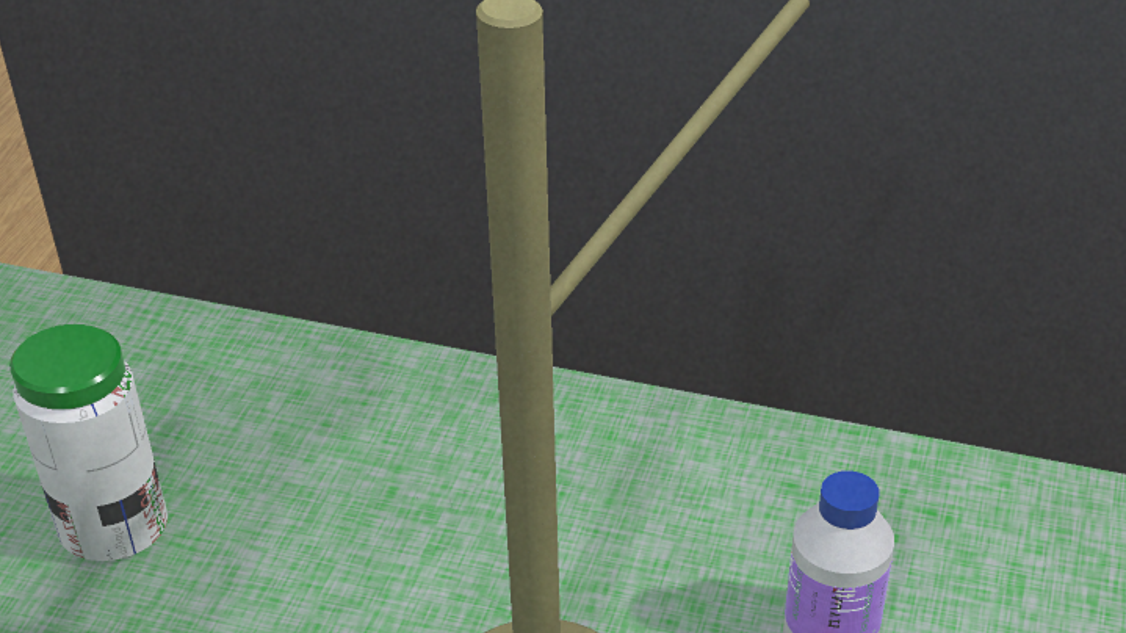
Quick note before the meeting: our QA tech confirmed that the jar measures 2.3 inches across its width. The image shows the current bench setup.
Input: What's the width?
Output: 2.3 inches
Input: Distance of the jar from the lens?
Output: roughly 36.6 inches
